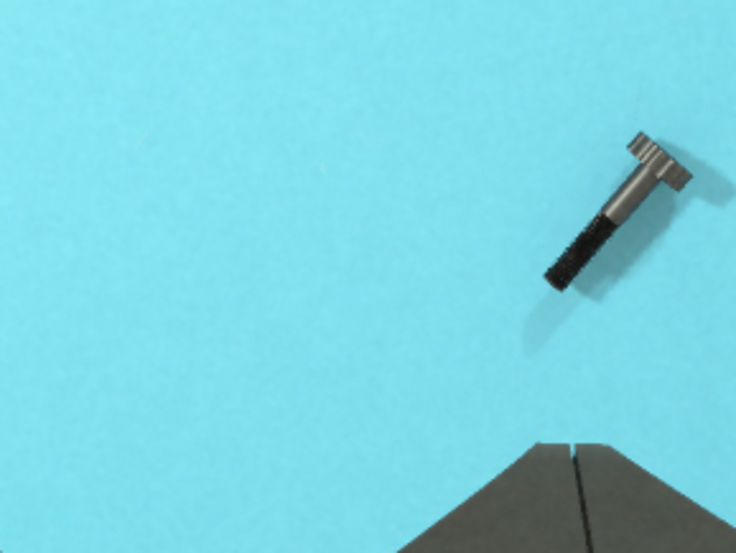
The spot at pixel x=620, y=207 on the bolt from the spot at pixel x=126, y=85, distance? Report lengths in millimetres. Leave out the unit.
111
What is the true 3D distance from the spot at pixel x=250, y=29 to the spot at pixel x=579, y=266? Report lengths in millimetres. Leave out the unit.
86
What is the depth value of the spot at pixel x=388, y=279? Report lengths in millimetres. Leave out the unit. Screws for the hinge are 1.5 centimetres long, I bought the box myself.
251
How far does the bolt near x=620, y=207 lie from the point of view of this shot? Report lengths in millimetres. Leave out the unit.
227
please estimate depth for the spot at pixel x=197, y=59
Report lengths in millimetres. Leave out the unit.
250
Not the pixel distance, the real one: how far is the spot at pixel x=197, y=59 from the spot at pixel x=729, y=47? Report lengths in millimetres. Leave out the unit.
113
